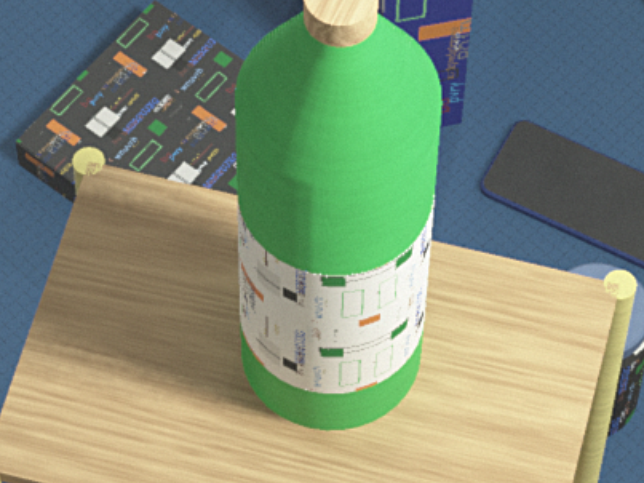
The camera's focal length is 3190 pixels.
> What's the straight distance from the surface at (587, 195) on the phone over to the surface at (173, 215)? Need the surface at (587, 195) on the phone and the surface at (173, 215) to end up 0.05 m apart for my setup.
About 0.69 m.
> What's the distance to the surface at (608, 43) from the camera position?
About 2.31 m.
